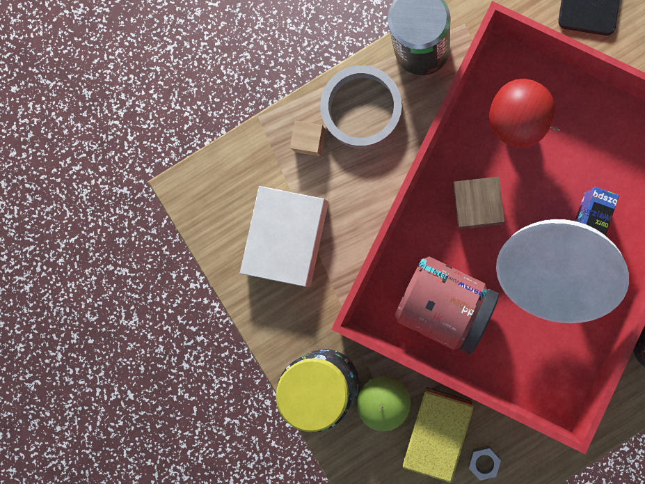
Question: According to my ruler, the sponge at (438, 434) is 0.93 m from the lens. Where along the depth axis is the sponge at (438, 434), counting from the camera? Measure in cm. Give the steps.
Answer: Distance from the camera ≈ 93.0 cm (as stated)
No estimate is needed, so the answer is 93.0 cm.
